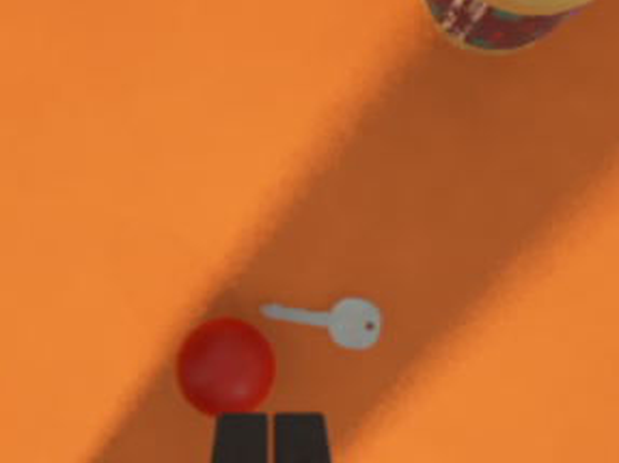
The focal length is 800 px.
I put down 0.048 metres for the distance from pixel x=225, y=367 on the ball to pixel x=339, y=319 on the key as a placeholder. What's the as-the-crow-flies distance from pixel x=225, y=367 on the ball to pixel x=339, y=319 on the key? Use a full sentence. The distance from pixel x=225, y=367 on the ball to pixel x=339, y=319 on the key is 0.061 metres.
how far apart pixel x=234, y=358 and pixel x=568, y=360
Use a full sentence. The distance from pixel x=234, y=358 to pixel x=568, y=360 is 0.145 metres.
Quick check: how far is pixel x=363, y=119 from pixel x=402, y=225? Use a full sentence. In the real scene, pixel x=363, y=119 and pixel x=402, y=225 are separated by 0.049 metres, point to point.
